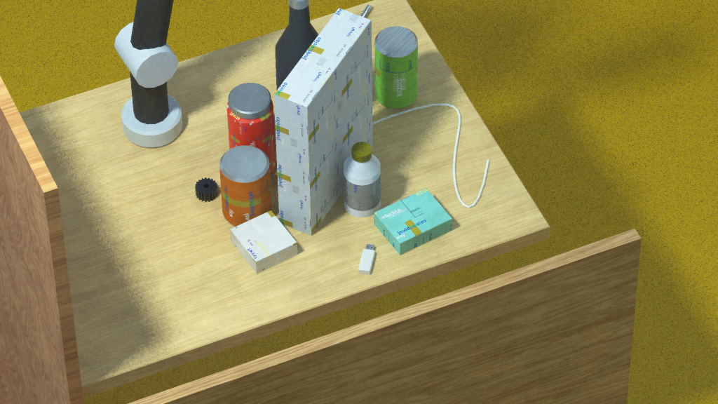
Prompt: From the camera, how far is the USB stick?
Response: 4.87 metres.

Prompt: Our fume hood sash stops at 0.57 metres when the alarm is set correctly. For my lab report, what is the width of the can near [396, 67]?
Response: 0.06 metres.

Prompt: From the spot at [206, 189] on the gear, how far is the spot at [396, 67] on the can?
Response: 0.35 metres.

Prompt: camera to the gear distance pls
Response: 4.95 metres.

